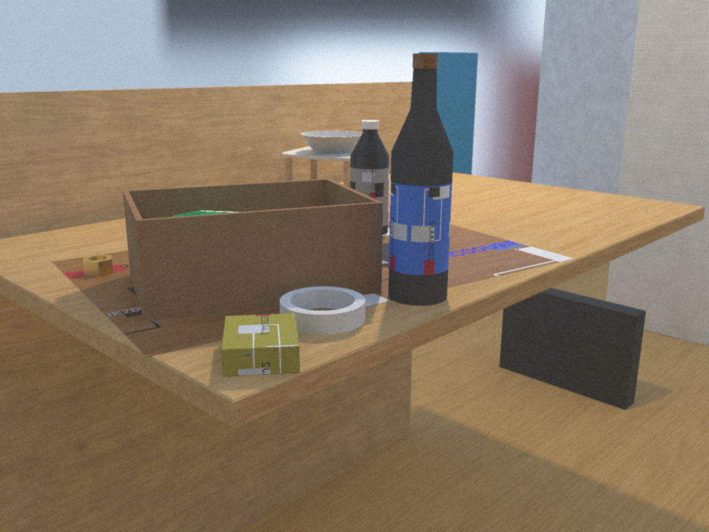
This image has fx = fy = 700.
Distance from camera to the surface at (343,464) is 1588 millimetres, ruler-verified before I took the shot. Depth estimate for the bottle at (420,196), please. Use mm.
About 651 millimetres
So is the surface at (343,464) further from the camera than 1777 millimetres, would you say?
No
